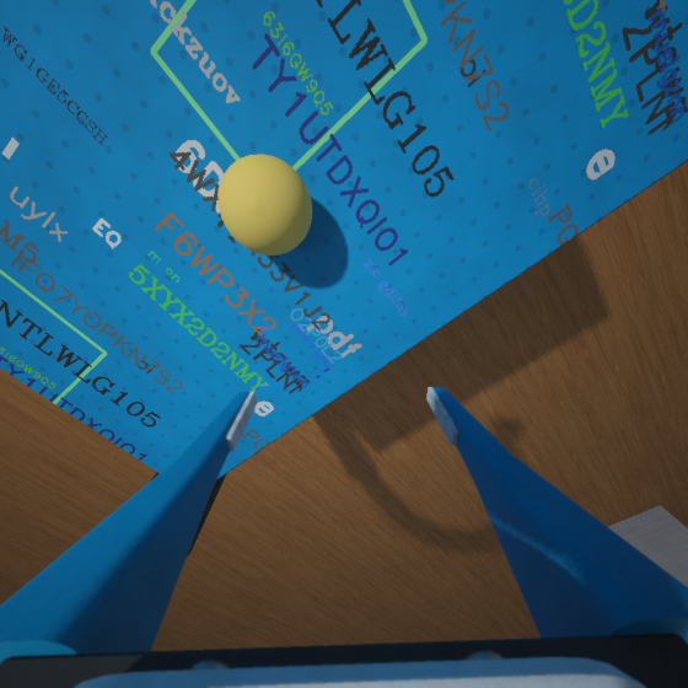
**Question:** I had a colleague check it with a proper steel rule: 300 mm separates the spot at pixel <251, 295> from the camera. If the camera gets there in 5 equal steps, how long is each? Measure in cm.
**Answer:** 6 centimeters

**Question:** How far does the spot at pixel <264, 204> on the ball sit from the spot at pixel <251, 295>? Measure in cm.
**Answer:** ~12.4 centimeters

